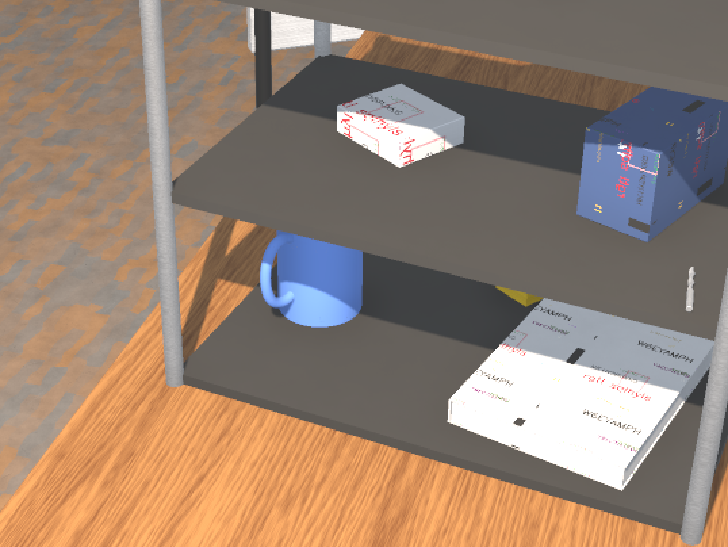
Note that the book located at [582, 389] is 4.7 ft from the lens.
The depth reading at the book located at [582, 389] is 4.7 ft.
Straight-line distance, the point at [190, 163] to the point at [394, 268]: 7.7 ft.
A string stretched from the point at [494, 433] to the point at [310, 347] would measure 0.8 ft.
